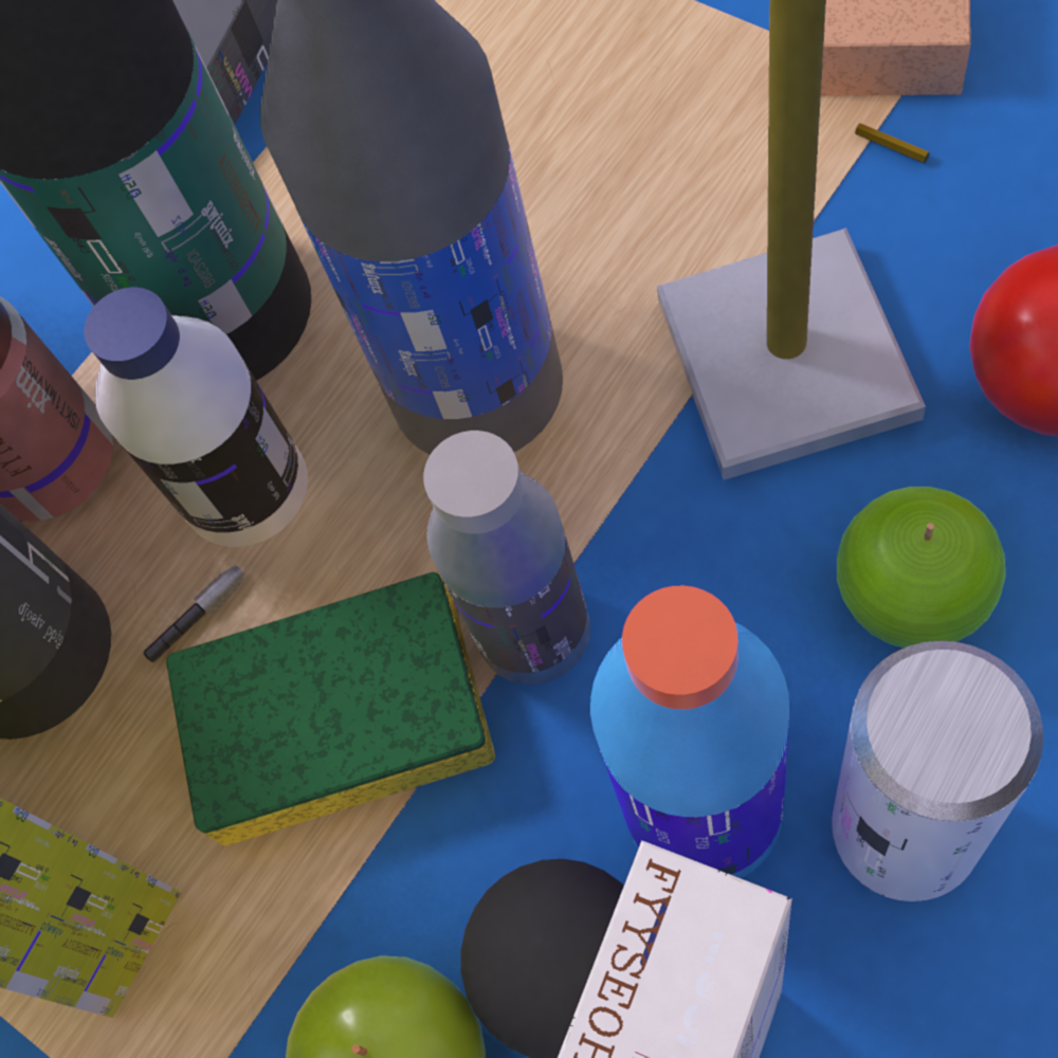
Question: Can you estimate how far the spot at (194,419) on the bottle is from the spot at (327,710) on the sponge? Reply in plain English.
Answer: Roughly 11.9 cm in a straight line.

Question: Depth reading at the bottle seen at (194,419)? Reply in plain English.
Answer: It's about 53.8 cm away.

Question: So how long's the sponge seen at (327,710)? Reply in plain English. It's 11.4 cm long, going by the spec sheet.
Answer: It's 11.4 cm long.

